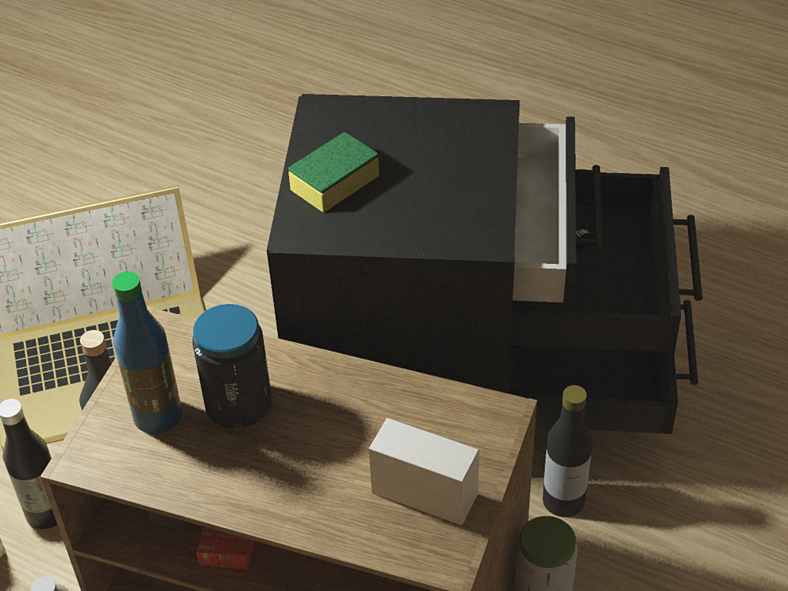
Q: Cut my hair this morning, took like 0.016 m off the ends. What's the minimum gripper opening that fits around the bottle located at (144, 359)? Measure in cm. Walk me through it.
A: Distance ~ 156.9 cm
Edge pixels: (117, 358), (167, 346)
Apparent size = sqrt((167 - 117)**2 + (358 - 346)**2) = 51 px
Focal length ~ 1380 px
True size = distance * apparent size / focal length = 156.9 * 51 / 1380 = 5.8 cm
